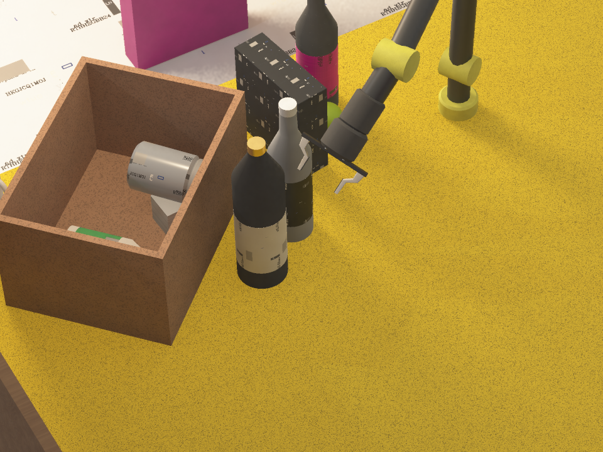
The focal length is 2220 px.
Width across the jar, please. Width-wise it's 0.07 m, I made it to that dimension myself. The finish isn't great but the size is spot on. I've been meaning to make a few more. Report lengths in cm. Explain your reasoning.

Real span = 7.0 cm, as given
Answer: 7.0 cm
